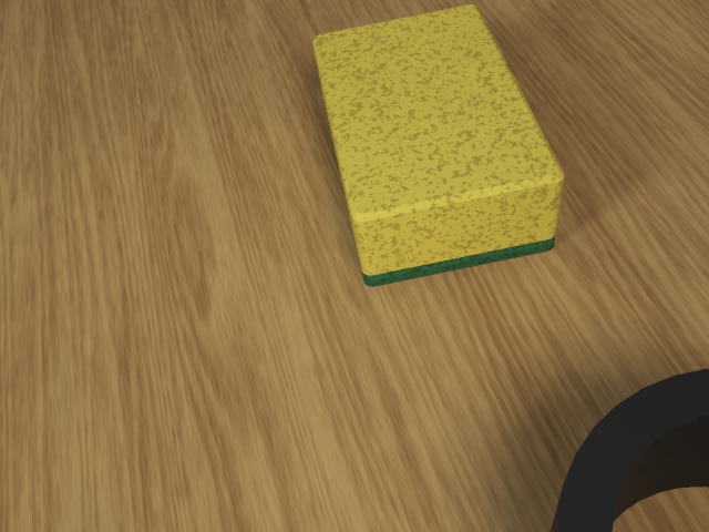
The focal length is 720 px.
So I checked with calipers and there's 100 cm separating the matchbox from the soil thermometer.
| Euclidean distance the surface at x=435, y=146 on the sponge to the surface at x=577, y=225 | 7 cm |
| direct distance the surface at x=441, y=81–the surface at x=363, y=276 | 8 cm |
